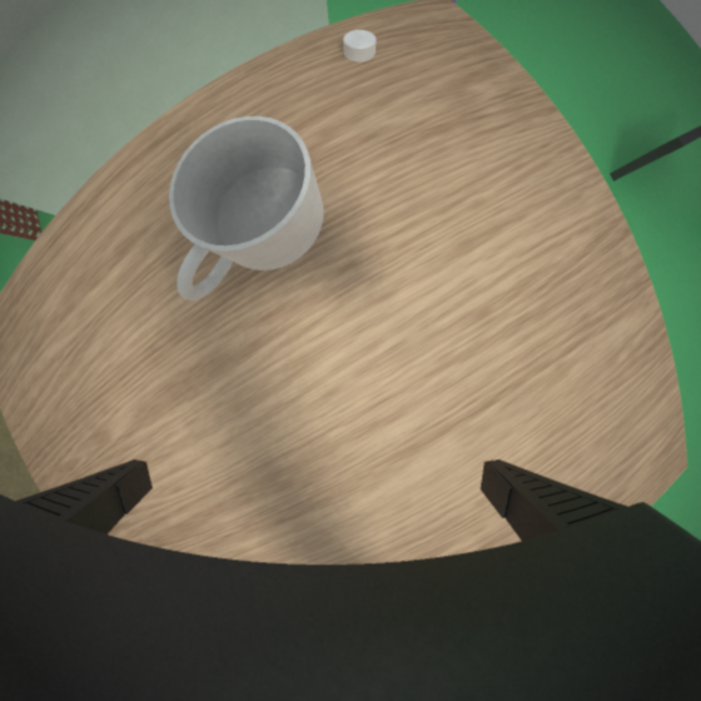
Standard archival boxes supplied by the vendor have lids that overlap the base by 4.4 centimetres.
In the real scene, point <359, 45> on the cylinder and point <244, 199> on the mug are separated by 17.6 centimetres, point to point.
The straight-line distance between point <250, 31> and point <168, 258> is 57.8 centimetres.
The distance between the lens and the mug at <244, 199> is 23.3 centimetres.
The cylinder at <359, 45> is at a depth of 20.1 centimetres.
